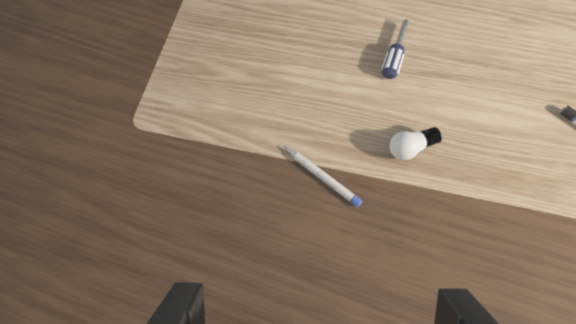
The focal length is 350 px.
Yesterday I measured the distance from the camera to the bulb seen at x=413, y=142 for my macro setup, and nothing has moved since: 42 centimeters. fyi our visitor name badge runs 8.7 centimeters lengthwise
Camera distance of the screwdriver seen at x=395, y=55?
48 centimeters

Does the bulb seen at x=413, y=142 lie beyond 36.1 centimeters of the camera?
yep

